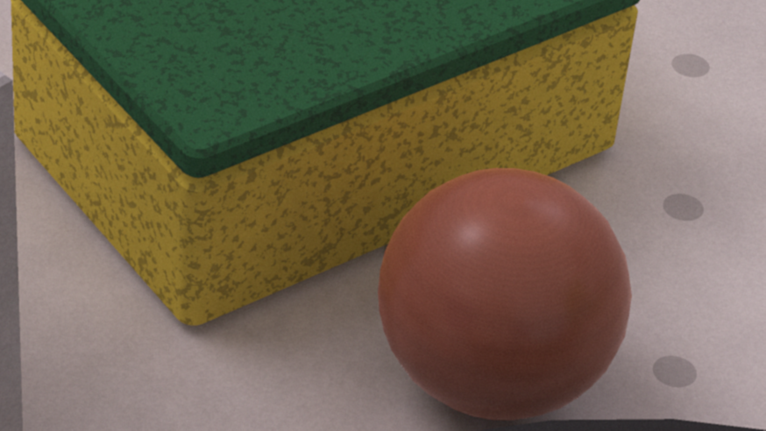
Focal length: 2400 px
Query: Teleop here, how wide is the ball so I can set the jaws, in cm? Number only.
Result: 3.9
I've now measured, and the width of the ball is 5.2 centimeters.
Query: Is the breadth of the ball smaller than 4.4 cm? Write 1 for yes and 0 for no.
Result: 0
